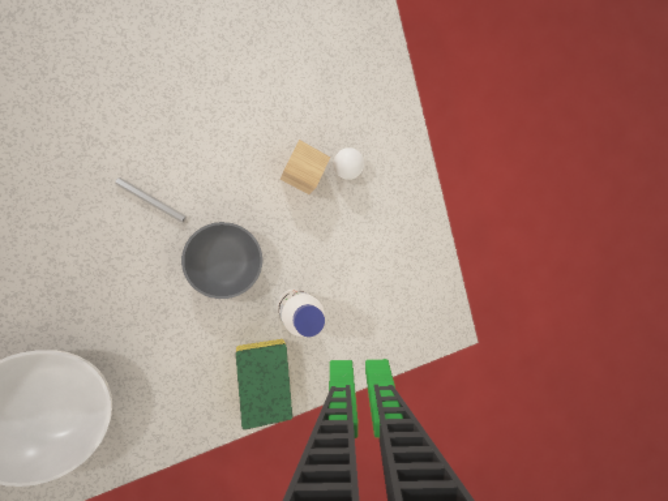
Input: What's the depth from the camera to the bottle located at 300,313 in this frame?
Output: It's 12.1 in away.
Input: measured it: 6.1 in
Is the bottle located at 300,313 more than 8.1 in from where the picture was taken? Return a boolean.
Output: false
